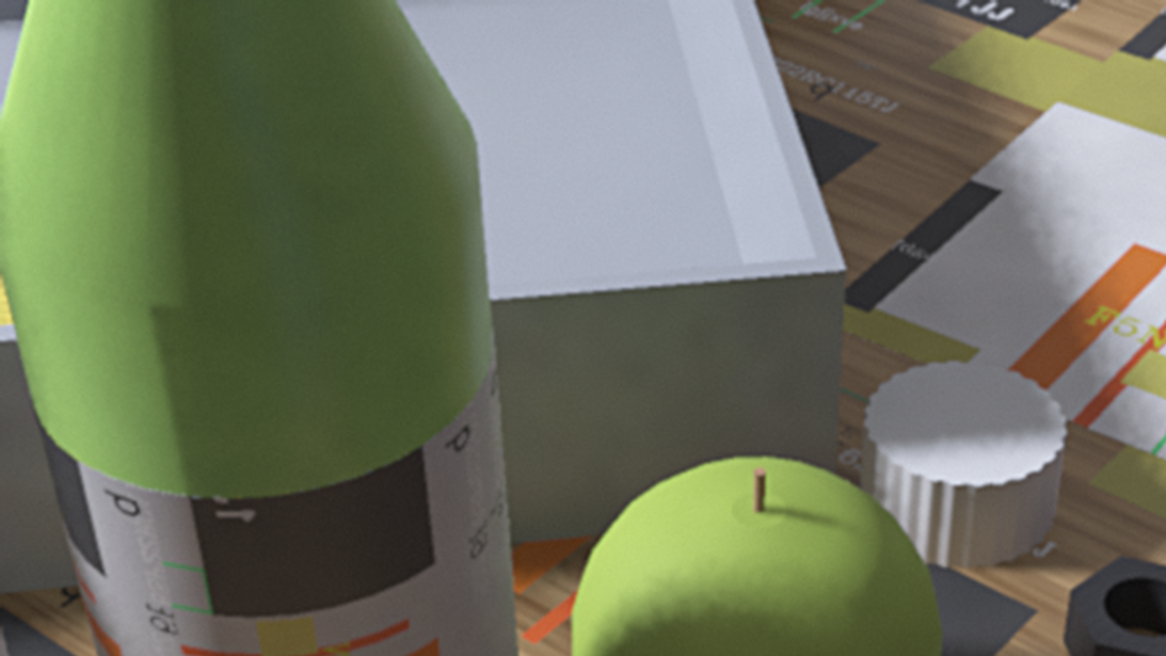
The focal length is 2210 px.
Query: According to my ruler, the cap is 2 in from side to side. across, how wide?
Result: 2 in
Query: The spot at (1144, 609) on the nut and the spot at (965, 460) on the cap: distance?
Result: 2 in
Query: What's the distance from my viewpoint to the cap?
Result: 22 in
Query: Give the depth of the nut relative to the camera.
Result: 22 in
